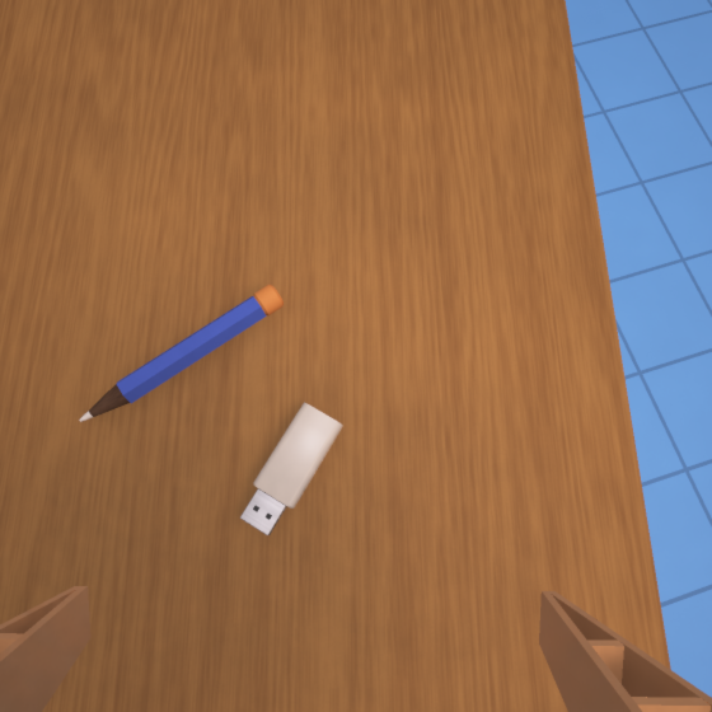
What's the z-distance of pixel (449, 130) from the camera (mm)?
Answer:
250mm
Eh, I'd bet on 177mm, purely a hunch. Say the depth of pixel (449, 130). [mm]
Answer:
250mm
